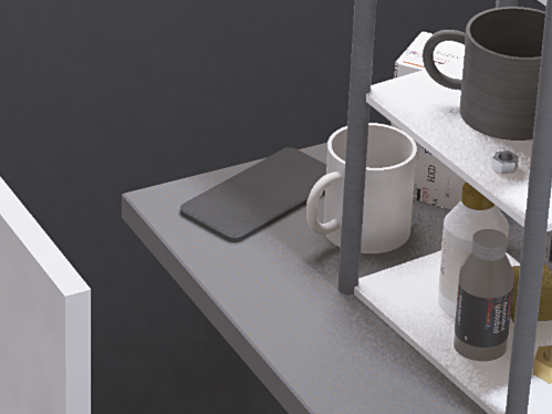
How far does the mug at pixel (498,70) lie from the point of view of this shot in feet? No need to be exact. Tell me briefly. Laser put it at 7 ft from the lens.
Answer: That's 7 ft.
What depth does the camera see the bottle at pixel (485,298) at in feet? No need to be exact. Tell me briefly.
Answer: Depth: 7 ft.
